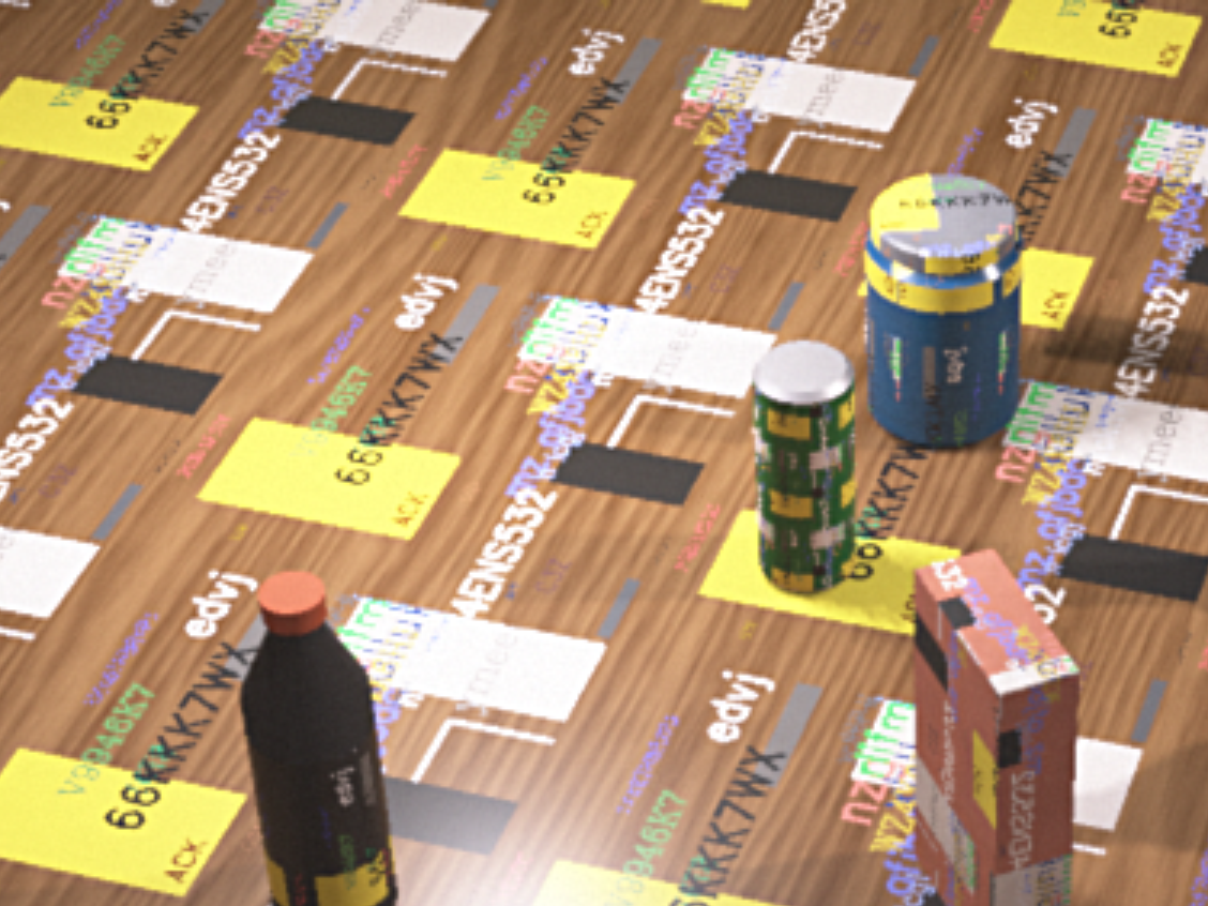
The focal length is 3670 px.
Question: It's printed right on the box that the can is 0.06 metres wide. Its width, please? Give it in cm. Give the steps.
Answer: True size = 6.0 cm (your figure)
Answer: 6.0 cm
